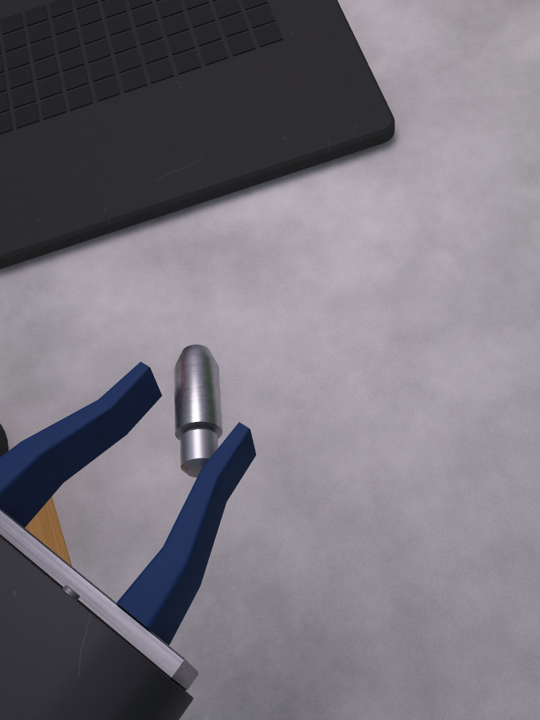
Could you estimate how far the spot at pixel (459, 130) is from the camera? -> Estimated at 16.2 inches.
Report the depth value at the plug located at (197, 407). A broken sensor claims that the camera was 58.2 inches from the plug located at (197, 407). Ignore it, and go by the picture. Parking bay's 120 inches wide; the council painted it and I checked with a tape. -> 8.7 inches from the camera.
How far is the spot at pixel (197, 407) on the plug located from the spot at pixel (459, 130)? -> ~11.1 inches
